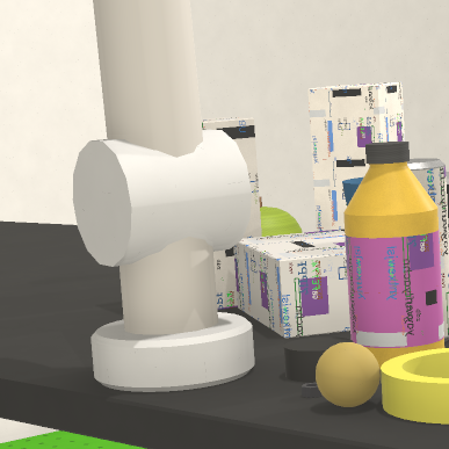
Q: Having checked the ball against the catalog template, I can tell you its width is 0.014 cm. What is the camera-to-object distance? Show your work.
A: 0.014 cm can't be right, so I'll go by the picture.
Actual size ≈ 3.9 cm
Opposite edges: (316, 374), (379, 374)
Apparent size = 379 − 316 = 63 px
Focal length ≈ 1430 px
Distance from the camera = focal length × actual size / apparent size = 1430 × 3.9 / 63 = 88.5 cm
